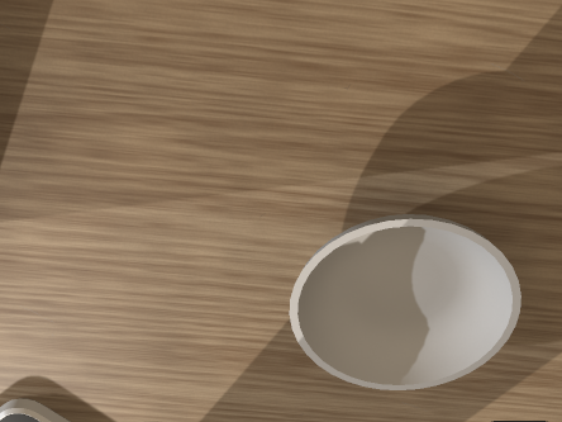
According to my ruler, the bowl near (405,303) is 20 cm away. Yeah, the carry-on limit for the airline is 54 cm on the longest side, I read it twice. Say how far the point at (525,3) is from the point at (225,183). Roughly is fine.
8 cm
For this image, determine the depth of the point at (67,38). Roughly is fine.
The camera is 16 cm from the point at (67,38).
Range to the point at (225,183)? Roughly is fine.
Depth: 18 cm.
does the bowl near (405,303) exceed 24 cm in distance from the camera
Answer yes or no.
No.
